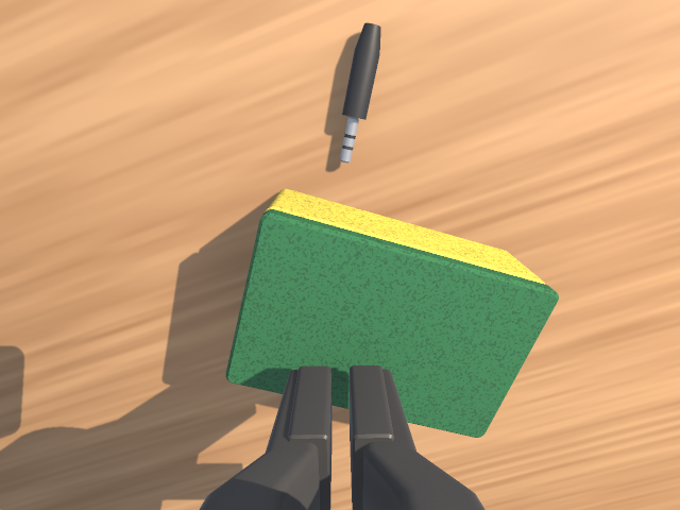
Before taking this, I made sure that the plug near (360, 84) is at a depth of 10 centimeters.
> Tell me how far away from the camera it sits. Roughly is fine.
10 centimeters.
